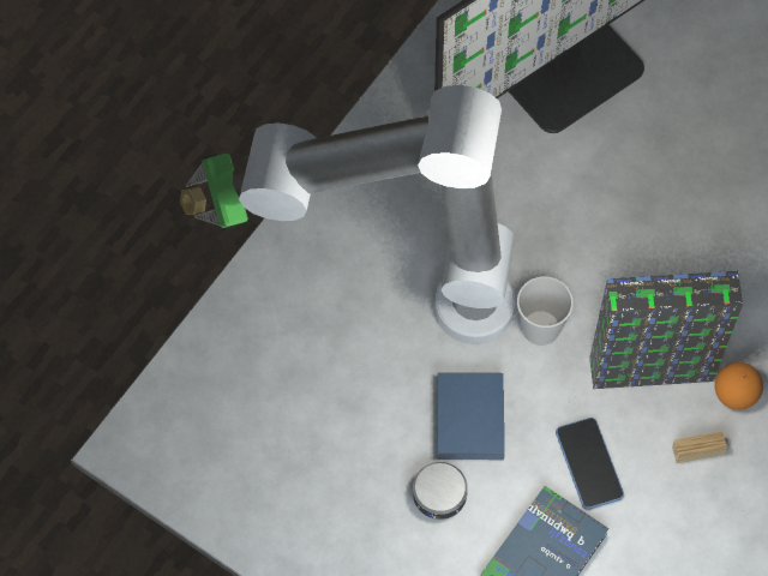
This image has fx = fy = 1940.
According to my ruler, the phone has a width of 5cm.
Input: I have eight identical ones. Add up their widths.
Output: 40cm
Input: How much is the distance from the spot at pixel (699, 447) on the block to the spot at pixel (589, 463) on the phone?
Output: Roughly 12cm
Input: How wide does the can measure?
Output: Roughly 6cm
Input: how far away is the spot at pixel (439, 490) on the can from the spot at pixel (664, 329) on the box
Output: Roughly 31cm
